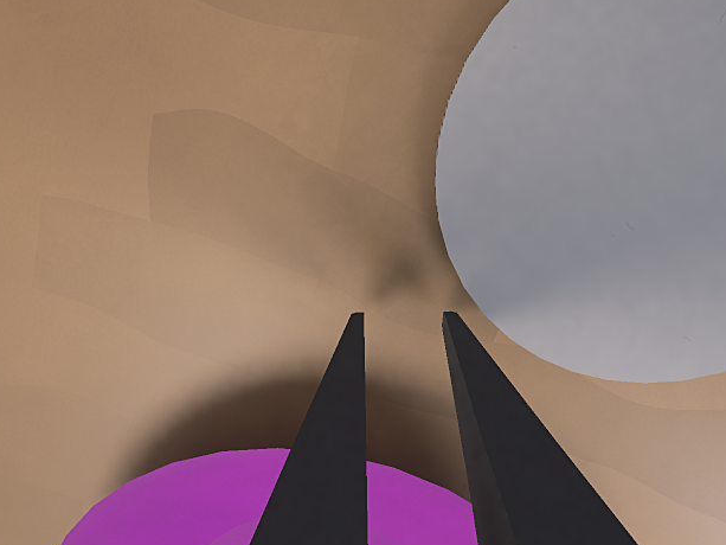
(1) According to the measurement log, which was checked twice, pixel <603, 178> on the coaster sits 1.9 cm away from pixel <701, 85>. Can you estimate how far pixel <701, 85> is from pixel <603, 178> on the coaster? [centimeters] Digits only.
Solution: 1.9
